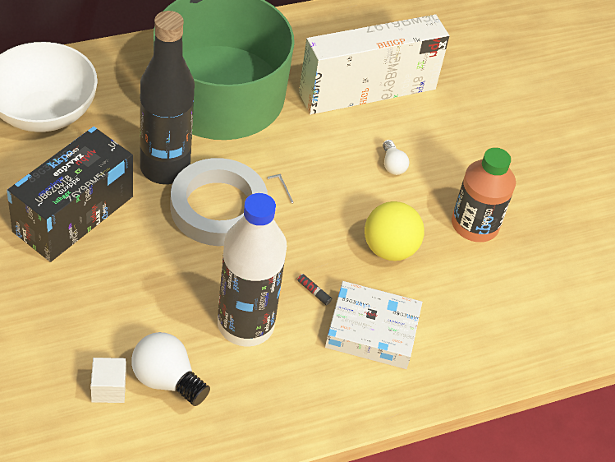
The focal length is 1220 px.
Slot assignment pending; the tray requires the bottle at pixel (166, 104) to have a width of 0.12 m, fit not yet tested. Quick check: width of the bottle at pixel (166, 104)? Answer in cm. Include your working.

Depth ≈ 133.6 cm
Edges: (140, 97), (193, 97)
Span in pixels = 193 − 140 = 53 px
Physical span = depth × span in pixels / focal length = 133.6 × 53 / 1220 = 5.8 cm
